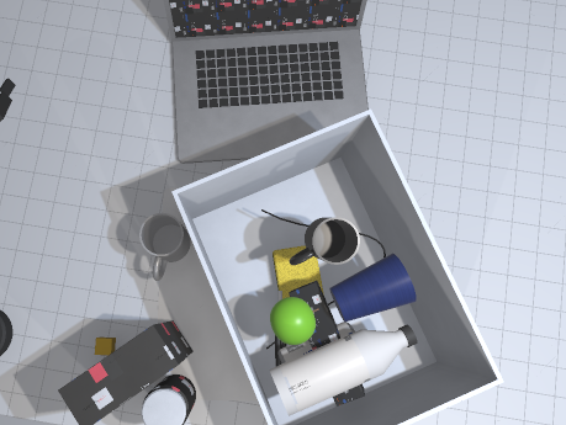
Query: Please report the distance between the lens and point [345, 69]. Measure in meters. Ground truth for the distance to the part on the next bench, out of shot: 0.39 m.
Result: 0.99 m
